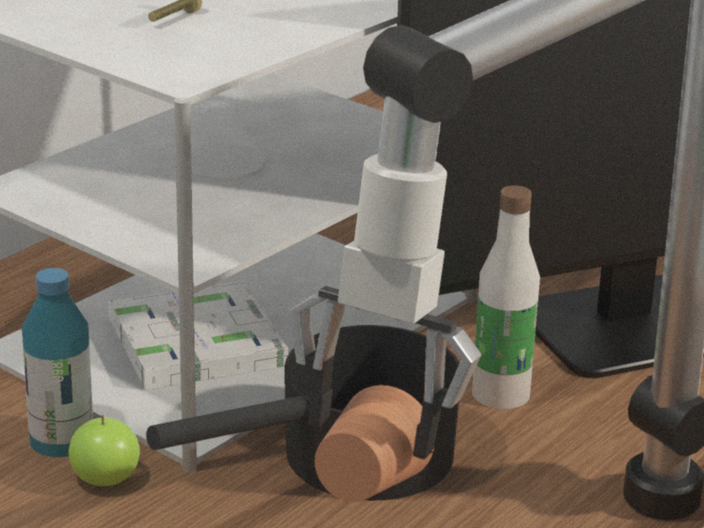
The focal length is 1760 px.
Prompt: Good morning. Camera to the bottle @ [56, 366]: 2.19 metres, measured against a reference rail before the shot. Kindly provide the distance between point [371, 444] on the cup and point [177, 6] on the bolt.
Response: 0.72 metres

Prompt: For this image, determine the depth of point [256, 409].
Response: 2.11 metres

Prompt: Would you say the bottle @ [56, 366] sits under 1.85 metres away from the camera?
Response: Nope

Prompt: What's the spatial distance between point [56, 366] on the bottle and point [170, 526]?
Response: 0.25 metres

